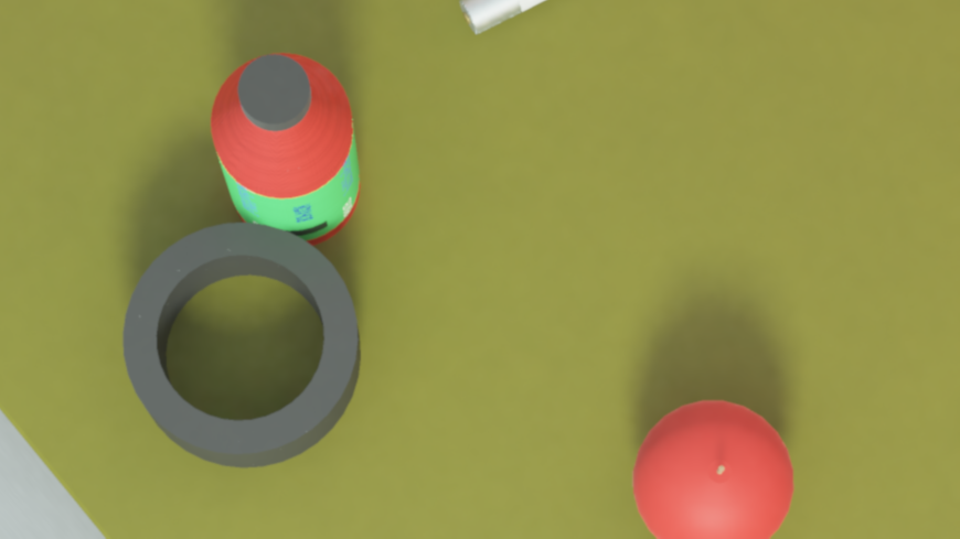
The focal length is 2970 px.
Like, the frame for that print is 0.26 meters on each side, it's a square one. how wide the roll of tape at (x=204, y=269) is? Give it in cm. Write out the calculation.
Depth ≈ 134.4 cm
Edge pixels: (147, 408), (341, 279)
Span in the image = √((341 - 147)² + (408 - 279)²) = 233 px
Physical span = depth · span in the image / focal length = 134.4 · 233 / 2970 = 10.5 cm
